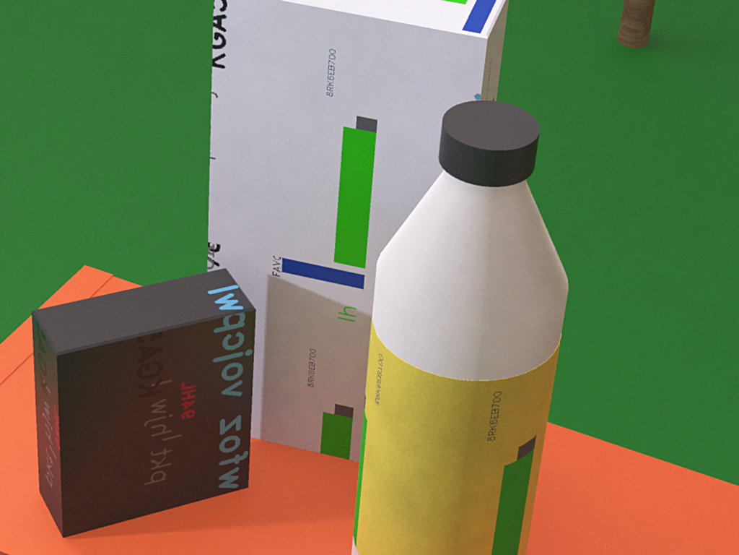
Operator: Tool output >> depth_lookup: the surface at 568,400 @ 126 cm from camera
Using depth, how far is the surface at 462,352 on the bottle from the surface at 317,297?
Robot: 11 cm
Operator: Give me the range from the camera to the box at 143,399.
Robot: 65 cm
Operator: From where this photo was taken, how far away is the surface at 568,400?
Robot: 126 cm
